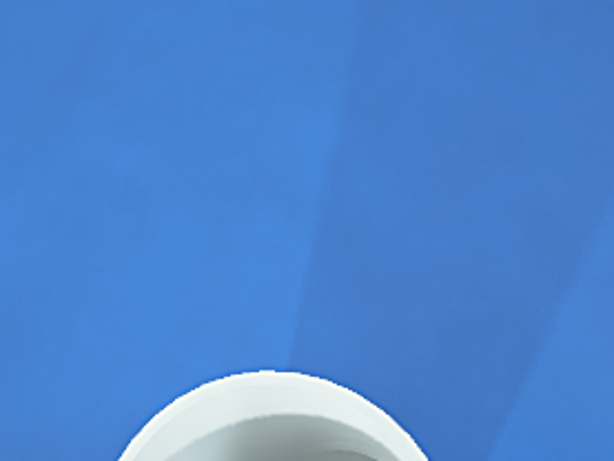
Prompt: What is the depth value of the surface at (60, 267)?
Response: 30.3 centimetres.

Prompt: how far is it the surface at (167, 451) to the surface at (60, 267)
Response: 13.5 centimetres.

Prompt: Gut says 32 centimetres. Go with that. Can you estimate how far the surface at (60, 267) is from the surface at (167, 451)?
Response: 13.5 centimetres.

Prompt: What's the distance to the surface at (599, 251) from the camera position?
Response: 25.6 centimetres.

